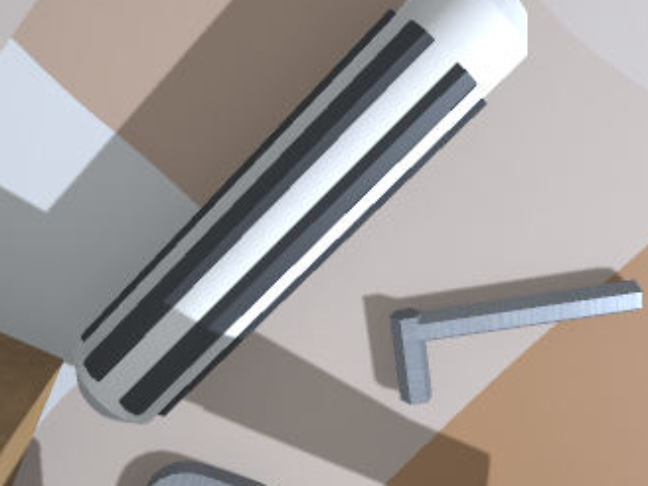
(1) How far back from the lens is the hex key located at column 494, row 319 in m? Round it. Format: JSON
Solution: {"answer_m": 0.11}
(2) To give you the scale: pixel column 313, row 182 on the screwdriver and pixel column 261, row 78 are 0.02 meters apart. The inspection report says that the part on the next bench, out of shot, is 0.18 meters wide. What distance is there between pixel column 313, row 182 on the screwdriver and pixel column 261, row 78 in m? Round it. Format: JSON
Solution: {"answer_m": 0.02}
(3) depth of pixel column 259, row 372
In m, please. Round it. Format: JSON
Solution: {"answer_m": 0.11}
